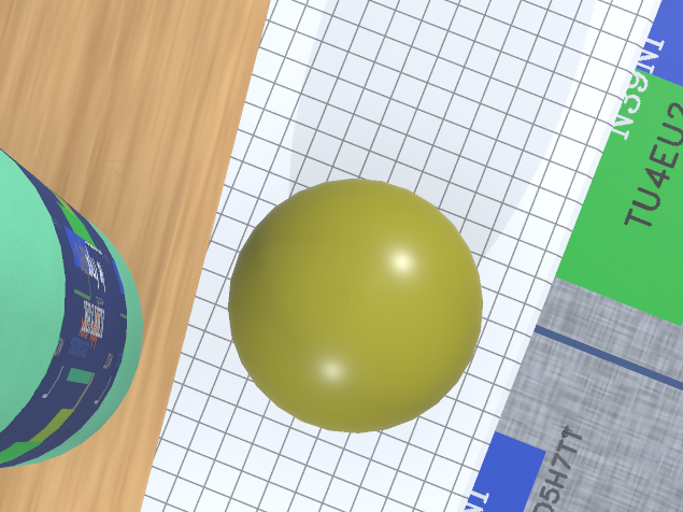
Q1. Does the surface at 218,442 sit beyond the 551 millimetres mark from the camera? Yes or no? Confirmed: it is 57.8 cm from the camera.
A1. yes

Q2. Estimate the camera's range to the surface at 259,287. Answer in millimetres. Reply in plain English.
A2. Along the camera's viewing axis, the surface at 259,287 is 522 millimetres out.

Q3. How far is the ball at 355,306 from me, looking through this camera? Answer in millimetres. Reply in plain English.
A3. The z-distance from the camera to the ball at 355,306 is 510 millimetres.

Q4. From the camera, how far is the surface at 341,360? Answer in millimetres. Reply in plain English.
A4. The camera is separated from the surface at 341,360 by 513 millimetres.

